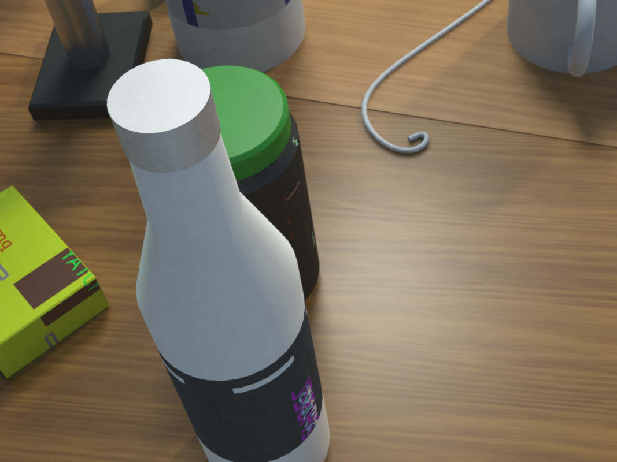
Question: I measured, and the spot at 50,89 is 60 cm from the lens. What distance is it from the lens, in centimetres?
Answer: 60 cm

